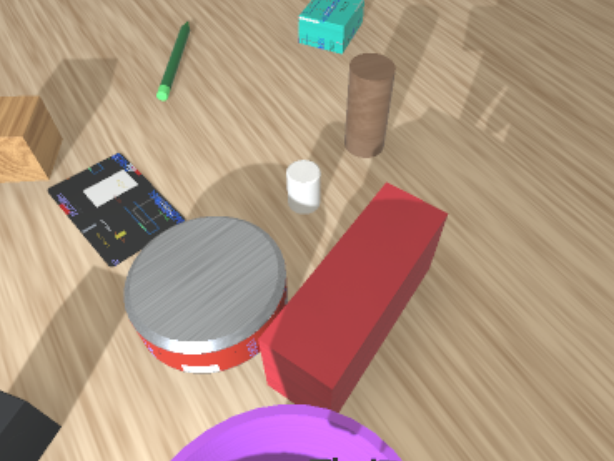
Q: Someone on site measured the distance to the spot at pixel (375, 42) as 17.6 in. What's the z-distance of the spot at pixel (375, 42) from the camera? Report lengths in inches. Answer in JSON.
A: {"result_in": 17.6}
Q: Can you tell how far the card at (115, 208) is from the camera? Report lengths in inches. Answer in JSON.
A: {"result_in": 13.1}
